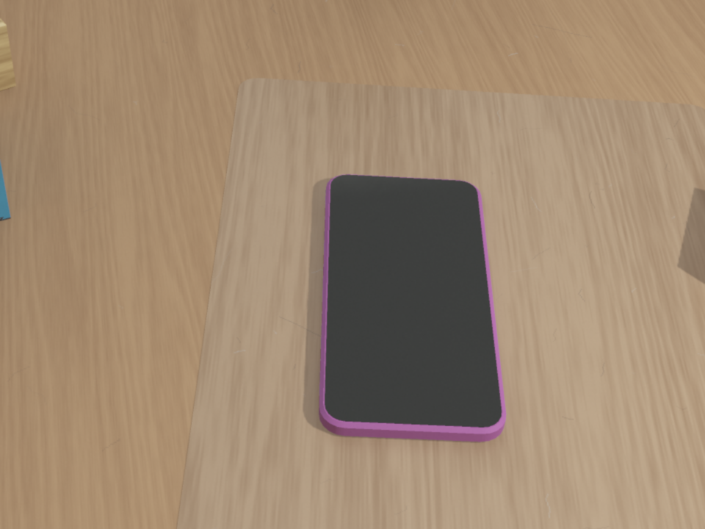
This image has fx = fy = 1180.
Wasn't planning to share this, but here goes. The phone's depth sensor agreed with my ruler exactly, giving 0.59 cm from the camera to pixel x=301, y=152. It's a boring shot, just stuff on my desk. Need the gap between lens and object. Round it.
0.59 cm can't be right. It looks like about 0.59 meters.
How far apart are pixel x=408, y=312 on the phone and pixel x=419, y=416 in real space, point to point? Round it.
Approx. 0.06 meters.
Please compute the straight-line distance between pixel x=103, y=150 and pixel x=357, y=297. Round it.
Approx. 0.16 meters.
